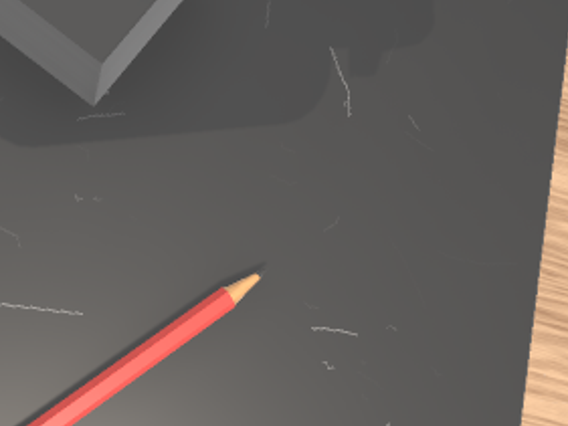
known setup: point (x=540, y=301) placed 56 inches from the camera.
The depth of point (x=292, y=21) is 13.4 inches.
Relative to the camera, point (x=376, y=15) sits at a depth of 14 inches.
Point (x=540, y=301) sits 56 inches from the camera.
